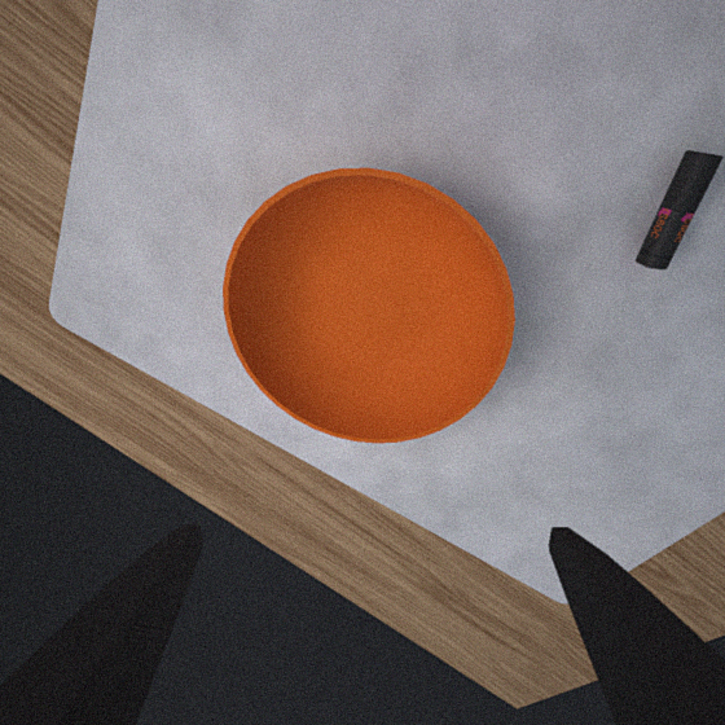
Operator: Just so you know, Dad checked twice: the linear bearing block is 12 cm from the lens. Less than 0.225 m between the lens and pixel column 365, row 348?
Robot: no
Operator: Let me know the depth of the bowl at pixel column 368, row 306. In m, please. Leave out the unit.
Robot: 0.258
